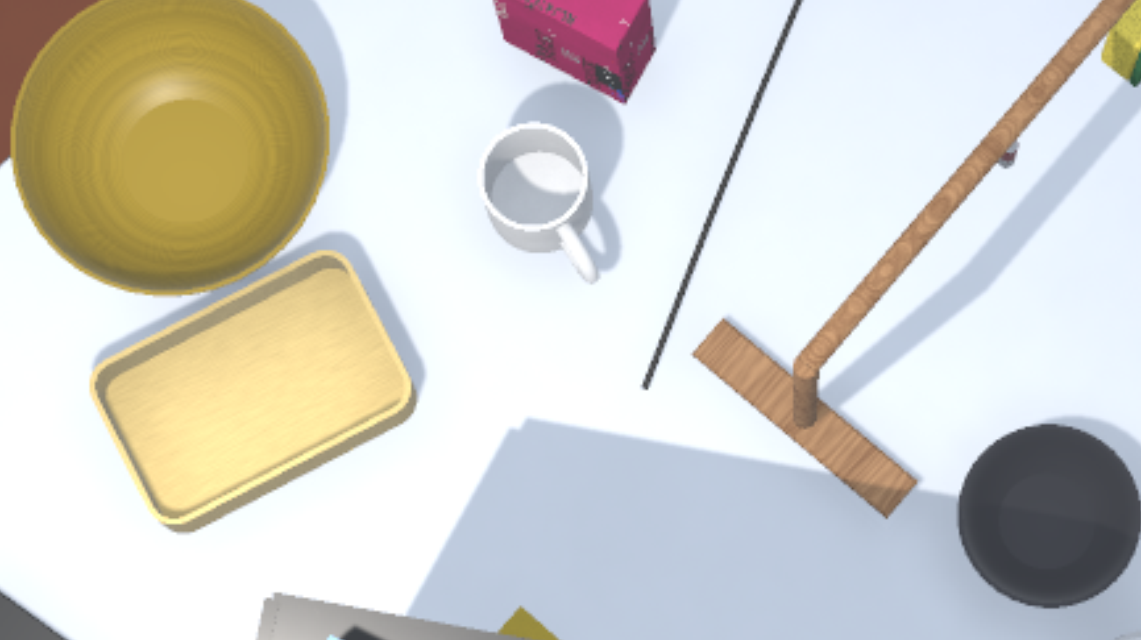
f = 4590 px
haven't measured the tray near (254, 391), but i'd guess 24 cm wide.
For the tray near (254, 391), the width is 18 cm.
